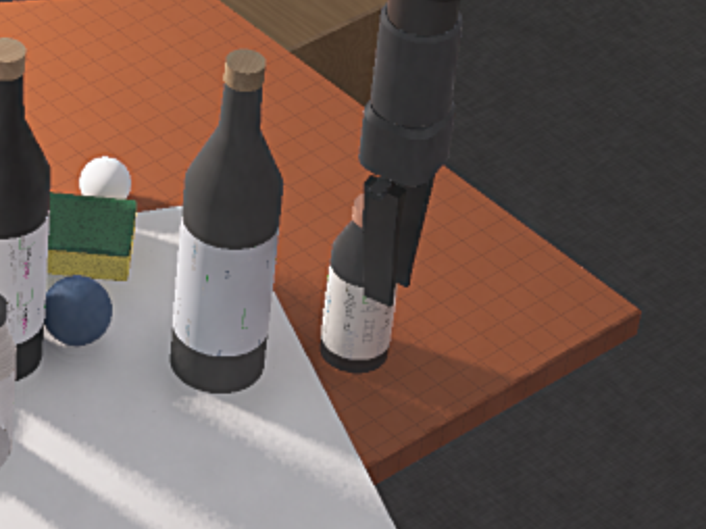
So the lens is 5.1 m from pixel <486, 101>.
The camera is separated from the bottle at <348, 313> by 2.94 m.
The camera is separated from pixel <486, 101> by 5.1 m.
